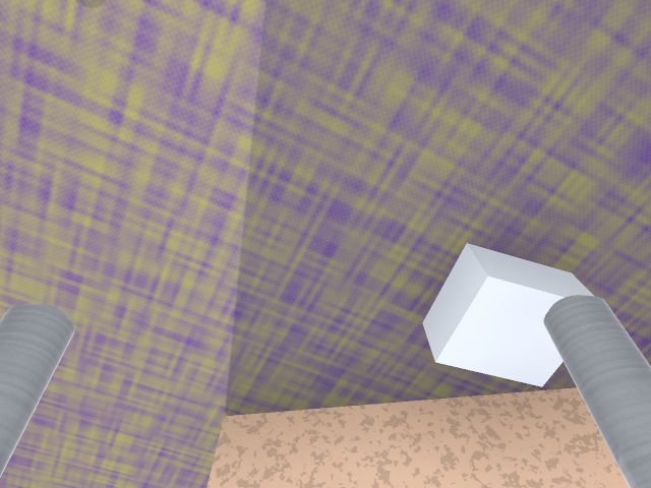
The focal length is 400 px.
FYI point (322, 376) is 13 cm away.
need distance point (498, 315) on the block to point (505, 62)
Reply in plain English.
5.7 cm

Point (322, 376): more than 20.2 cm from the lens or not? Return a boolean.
false

